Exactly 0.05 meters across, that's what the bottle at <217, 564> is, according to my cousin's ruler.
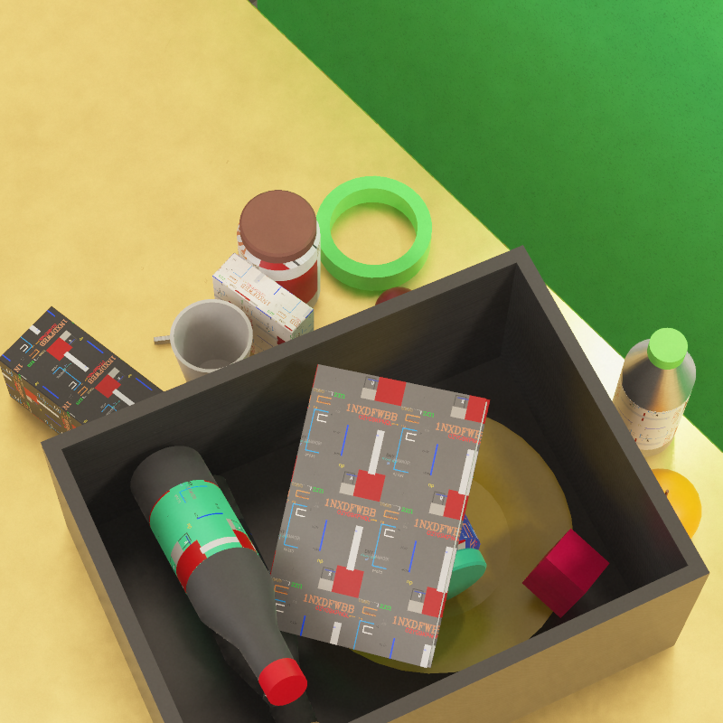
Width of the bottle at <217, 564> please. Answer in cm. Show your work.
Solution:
True span = 5.0 cm, as given
Answer: 5.0 cm
